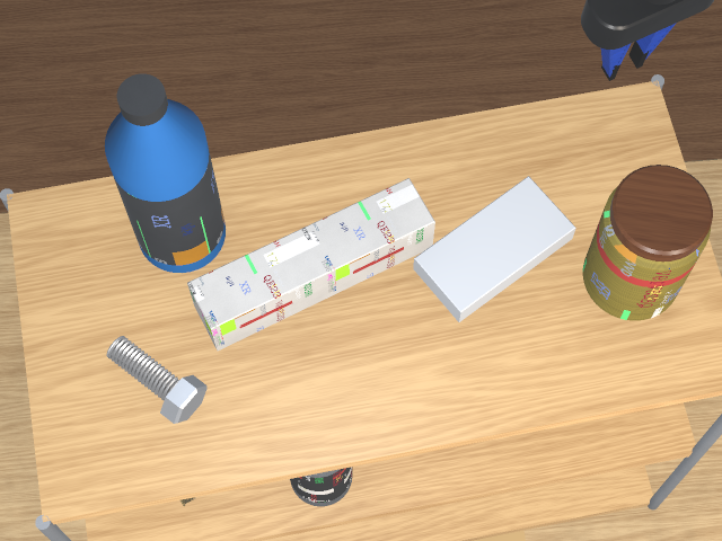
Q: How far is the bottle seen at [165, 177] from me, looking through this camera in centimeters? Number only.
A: 89.9
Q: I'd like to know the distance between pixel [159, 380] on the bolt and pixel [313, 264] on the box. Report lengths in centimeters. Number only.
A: 13.7
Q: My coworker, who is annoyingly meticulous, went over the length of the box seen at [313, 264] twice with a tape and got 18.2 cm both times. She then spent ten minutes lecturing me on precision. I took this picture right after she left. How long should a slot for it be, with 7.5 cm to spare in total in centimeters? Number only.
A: 25.7
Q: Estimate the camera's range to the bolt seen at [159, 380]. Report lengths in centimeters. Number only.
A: 98.3
